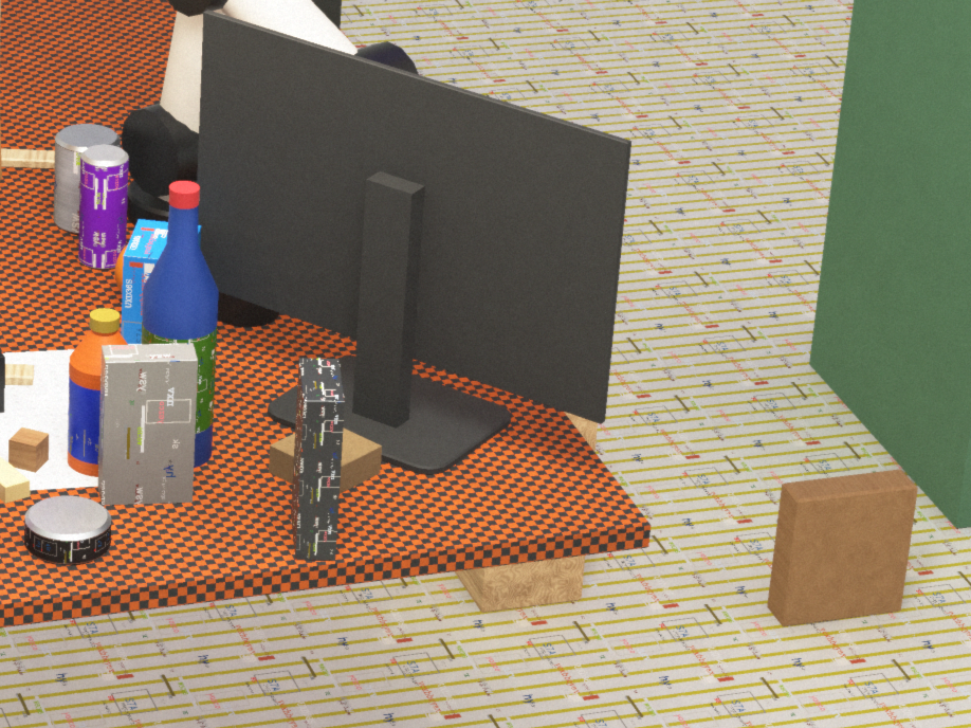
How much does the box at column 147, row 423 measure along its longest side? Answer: About 17cm
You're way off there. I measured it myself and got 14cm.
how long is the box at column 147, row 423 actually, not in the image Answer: 14cm
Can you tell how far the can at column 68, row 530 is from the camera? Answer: About 322cm
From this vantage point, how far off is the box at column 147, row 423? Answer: About 329cm
